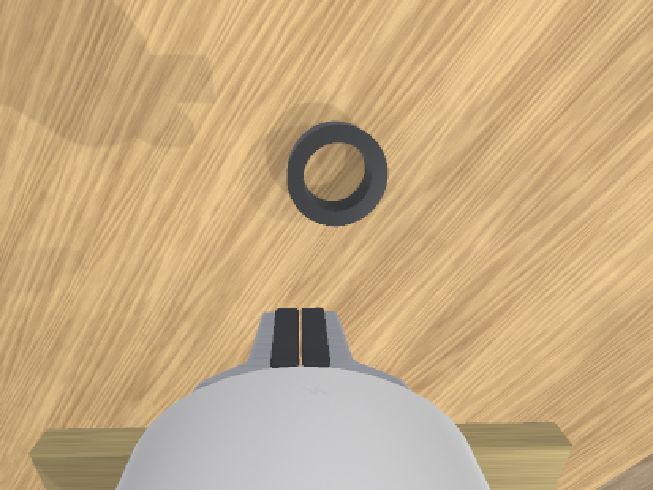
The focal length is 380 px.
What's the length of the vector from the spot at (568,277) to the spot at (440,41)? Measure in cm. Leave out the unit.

15.3

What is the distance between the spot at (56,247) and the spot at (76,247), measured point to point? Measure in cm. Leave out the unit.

1.1

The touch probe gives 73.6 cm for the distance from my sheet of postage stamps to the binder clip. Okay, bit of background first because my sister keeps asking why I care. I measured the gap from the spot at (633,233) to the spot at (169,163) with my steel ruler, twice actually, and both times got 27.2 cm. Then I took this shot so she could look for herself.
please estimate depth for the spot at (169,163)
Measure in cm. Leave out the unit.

20

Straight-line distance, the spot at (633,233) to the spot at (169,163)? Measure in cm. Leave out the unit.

27.2

